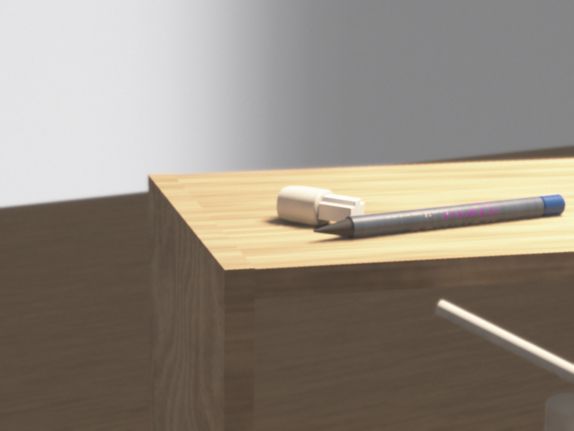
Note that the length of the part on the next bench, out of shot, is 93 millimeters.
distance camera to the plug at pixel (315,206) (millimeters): 601
